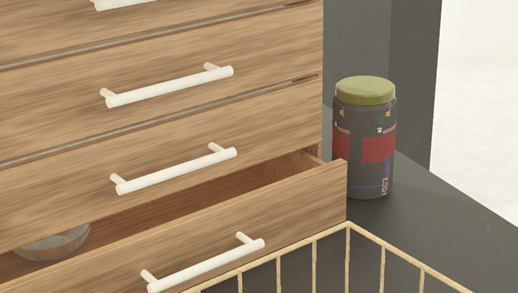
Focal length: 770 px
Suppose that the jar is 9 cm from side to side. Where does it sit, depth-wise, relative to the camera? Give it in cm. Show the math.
True span ≈ 9.0 cm (given)
Edges: (332, 137), (395, 138)
Apparent span = √((395 - 332)² + (138 - 137)²) = 63 px
Depth = focal length · true span / apparent span = 770 · 9.0 / 63 = 110.0 cm
